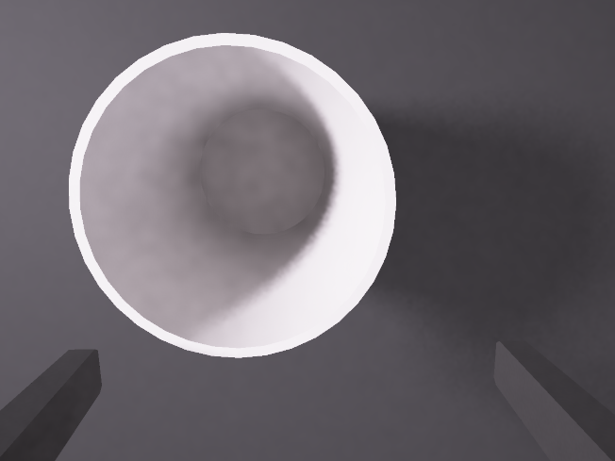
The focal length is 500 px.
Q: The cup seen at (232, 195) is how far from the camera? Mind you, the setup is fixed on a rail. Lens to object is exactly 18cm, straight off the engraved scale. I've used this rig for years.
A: It's 18cm away.
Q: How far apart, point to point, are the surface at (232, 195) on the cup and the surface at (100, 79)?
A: 6.1cm
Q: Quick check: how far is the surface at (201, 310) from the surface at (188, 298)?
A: I get 0.5cm.
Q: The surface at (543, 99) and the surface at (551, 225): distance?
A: 4.6cm
